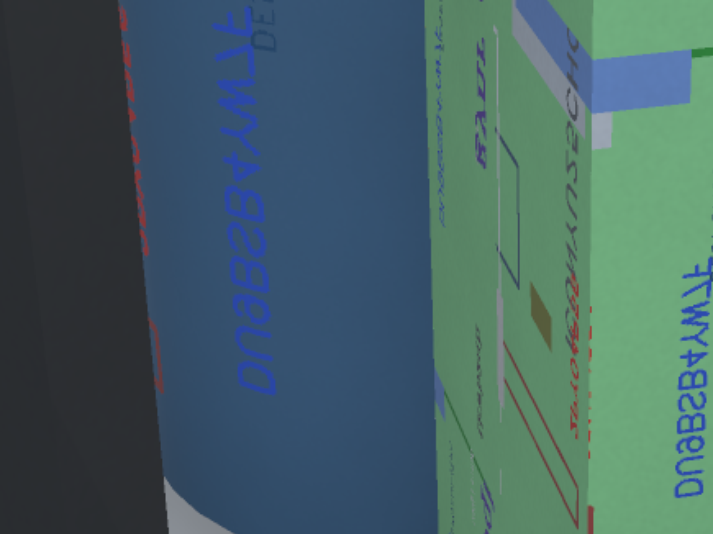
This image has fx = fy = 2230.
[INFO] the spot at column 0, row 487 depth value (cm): 14.2
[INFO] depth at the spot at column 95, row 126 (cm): 13
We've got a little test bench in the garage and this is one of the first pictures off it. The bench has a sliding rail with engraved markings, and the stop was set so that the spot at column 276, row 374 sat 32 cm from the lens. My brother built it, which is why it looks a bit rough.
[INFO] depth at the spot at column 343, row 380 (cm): 31.6
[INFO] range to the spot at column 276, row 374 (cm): 32
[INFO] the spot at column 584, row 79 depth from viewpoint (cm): 20.2
